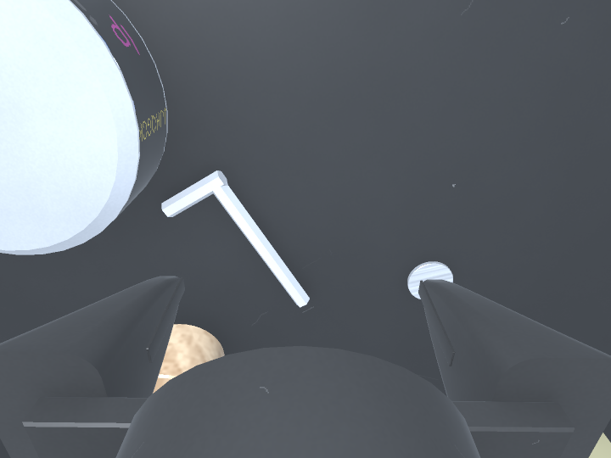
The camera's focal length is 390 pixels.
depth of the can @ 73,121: 0.102 meters.
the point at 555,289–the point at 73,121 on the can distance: 0.191 meters.
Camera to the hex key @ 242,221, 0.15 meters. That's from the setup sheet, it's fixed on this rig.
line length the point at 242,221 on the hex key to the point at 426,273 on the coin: 0.08 meters.
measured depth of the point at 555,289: 0.174 meters.
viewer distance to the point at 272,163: 0.145 meters.
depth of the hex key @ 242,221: 0.15 meters.
